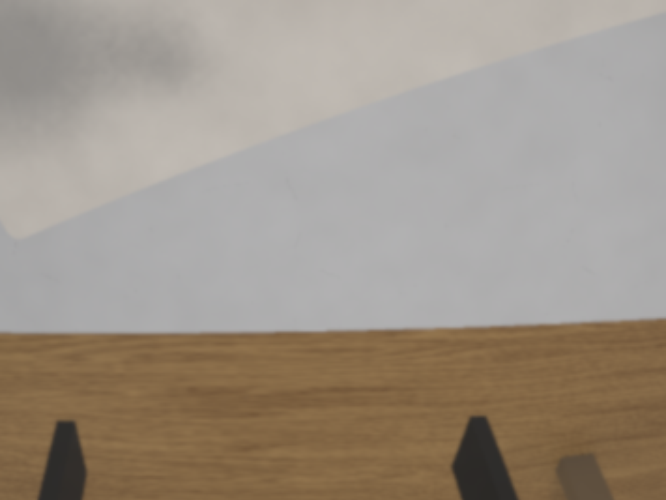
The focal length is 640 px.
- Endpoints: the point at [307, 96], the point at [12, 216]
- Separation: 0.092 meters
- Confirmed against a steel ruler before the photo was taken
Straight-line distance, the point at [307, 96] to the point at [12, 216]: 0.092 meters.
